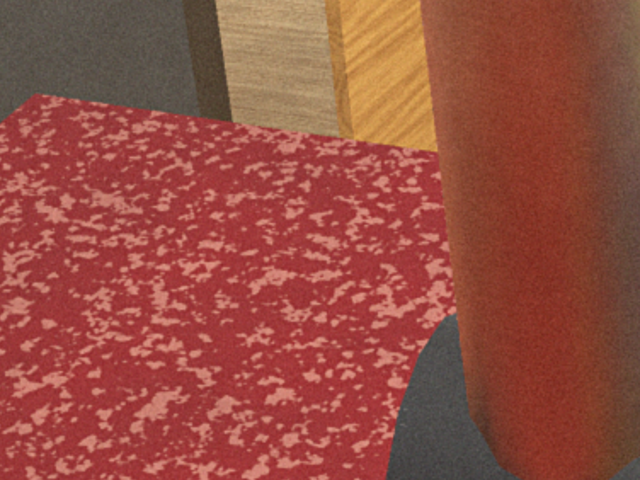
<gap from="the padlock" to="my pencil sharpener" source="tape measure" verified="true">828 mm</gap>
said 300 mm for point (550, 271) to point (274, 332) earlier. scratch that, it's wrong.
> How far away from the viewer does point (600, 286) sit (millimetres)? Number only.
485
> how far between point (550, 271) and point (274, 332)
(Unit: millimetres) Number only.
409
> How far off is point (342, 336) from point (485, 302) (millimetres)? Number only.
375
